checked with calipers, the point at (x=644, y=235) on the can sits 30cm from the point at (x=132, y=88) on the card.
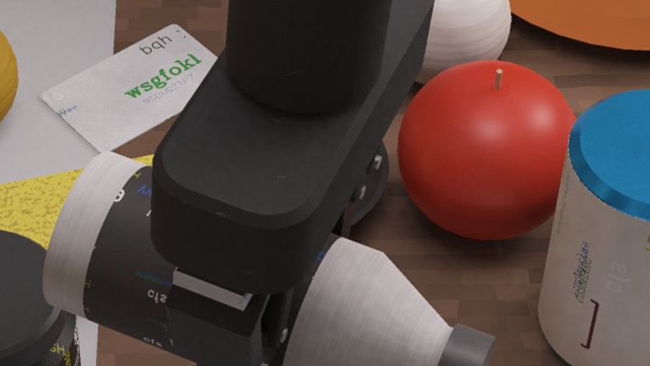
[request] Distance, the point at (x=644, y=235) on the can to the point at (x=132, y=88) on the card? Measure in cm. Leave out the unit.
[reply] 30
